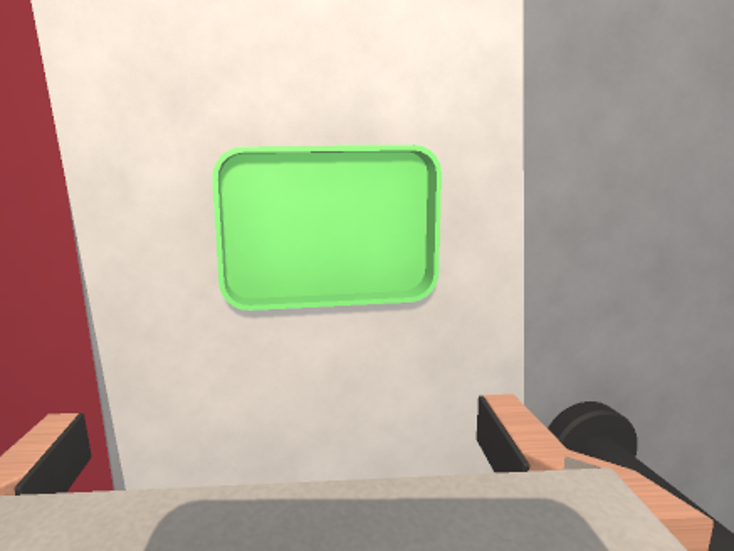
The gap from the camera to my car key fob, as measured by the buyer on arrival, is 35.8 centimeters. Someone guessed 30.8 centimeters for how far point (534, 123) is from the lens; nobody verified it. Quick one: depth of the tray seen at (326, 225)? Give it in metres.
Roughly 0.404 m

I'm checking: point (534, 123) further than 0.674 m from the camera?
No

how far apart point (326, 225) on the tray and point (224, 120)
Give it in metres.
Roughly 0.119 m

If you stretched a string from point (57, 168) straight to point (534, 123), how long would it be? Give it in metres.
Roughly 1.068 m

